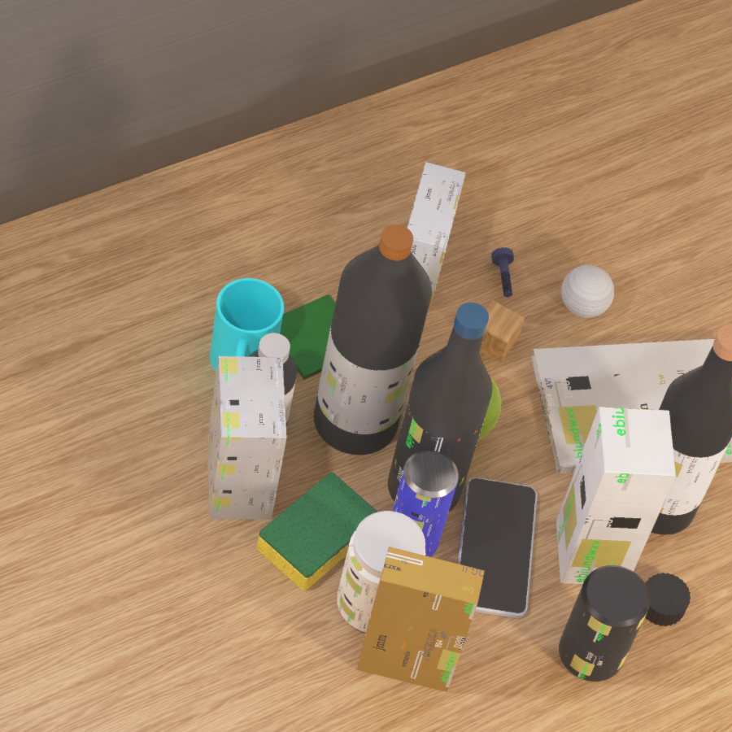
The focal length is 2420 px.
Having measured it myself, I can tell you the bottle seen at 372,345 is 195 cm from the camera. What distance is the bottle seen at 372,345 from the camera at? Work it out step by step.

Distance from the camera = 195.0 cm (given)
No estimate is needed, so the answer is 195.0 cm.
